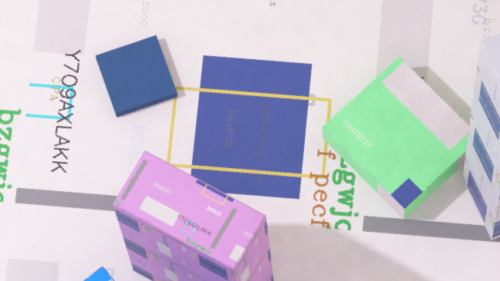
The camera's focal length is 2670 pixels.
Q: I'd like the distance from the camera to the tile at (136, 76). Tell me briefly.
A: About 6.4 feet from the camera.
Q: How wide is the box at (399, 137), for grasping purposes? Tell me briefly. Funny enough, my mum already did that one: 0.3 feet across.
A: 0.3 feet wide.
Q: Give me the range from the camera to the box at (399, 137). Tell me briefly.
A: 6.5 feet from the camera.
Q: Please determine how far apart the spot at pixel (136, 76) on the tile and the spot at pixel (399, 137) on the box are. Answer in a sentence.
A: I get 0.7 feet.
